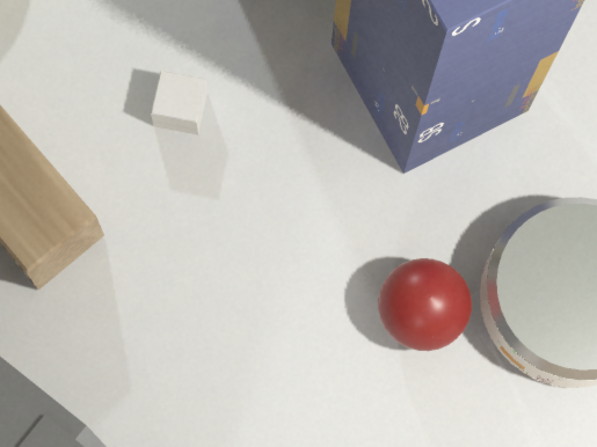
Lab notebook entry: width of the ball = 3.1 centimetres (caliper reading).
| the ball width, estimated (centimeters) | 3.1 |
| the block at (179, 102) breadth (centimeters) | 1.8 |
